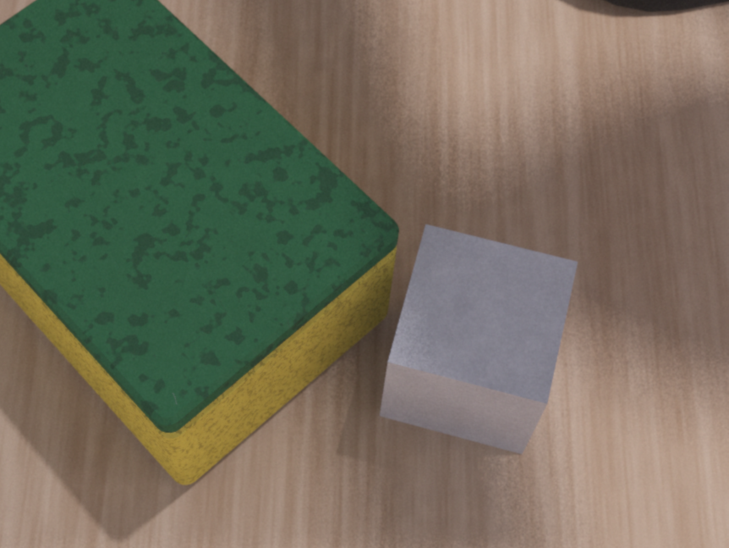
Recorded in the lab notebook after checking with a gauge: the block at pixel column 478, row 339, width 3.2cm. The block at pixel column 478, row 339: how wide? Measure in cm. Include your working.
Actual size = 3.2 cm, as given
So the width is 3.2 cm.
